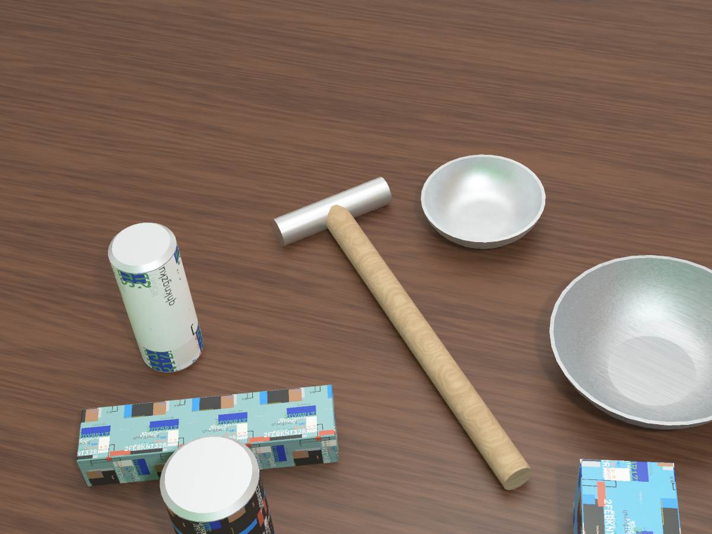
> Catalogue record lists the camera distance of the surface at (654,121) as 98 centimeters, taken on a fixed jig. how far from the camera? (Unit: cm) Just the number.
98
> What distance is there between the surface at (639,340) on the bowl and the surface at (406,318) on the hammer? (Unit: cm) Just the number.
16.7
